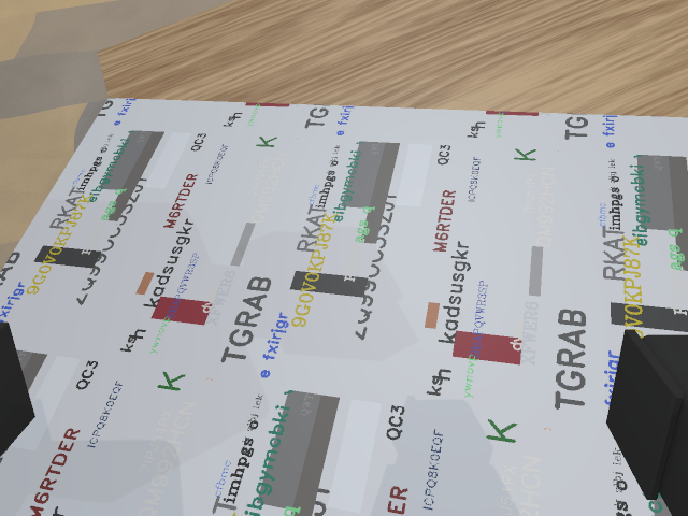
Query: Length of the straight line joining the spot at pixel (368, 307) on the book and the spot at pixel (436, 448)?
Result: 4.5 centimeters
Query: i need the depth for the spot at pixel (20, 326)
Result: 18.9 centimeters
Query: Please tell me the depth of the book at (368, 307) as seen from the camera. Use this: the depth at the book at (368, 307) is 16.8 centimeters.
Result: 16.8 centimeters
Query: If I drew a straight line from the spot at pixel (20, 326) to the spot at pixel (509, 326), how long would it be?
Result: 15.1 centimeters
